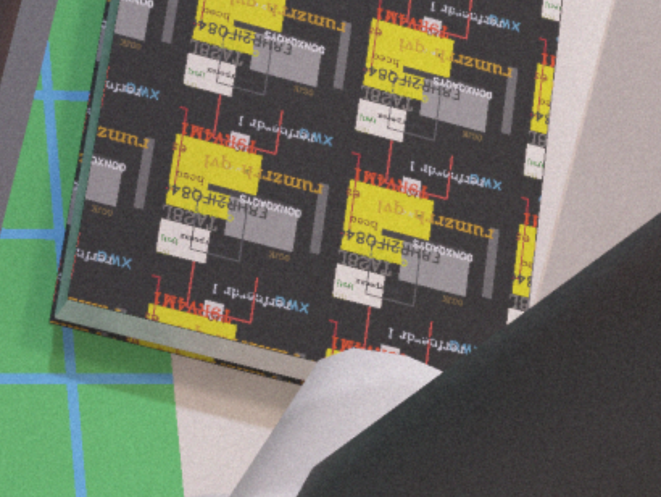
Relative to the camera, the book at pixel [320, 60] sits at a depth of 46.5 inches.
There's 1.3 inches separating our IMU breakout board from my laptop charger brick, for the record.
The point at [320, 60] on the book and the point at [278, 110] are 1.1 inches apart.
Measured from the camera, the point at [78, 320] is 44.8 inches away.
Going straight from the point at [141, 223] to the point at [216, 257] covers 1.2 inches.
